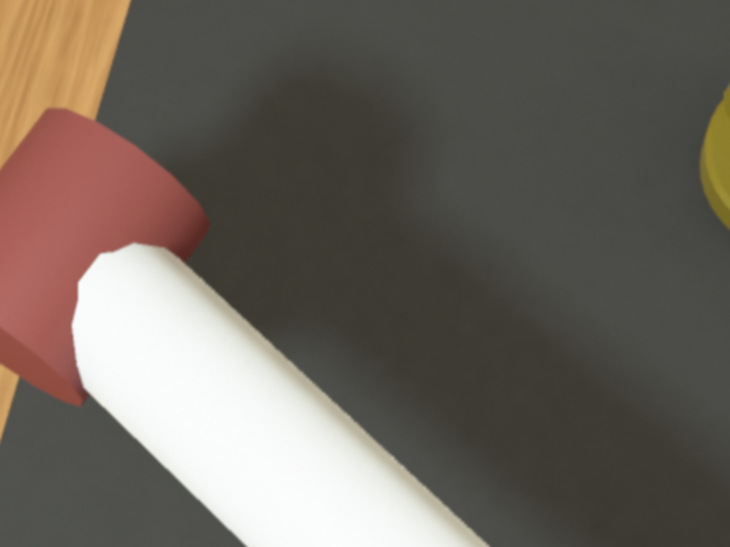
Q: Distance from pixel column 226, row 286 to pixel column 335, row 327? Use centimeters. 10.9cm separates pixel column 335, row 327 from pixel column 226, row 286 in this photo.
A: 10.9
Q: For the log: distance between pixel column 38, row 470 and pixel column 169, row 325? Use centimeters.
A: 50.2
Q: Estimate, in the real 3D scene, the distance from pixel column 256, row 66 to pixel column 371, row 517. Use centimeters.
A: 75.5
